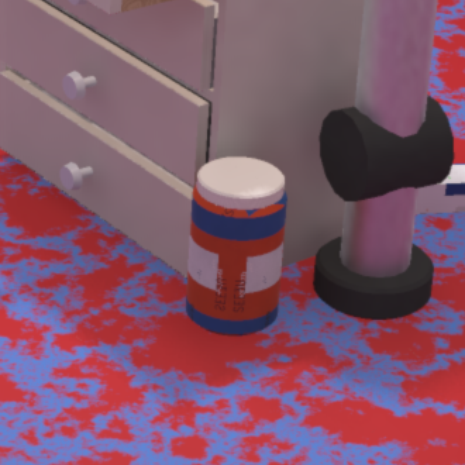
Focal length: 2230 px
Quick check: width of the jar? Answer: 0.09 m
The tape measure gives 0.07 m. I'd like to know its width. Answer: 0.07 m
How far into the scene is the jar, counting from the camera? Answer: 1.66 m
